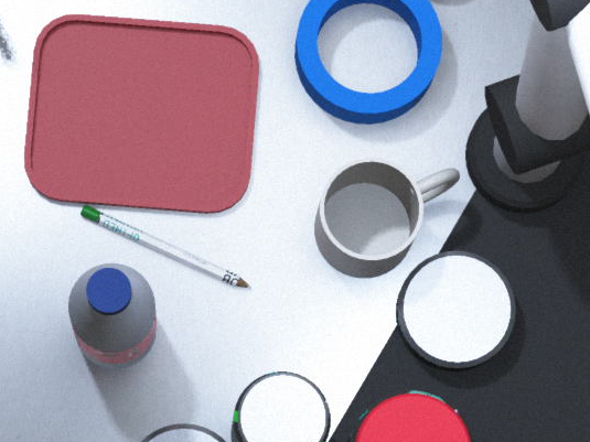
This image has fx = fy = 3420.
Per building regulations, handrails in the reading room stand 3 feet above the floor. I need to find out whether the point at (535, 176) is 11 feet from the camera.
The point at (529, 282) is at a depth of 8 feet.
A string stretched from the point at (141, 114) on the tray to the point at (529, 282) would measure 1 foot.
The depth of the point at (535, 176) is 8 feet.
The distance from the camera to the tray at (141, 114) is 8 feet.
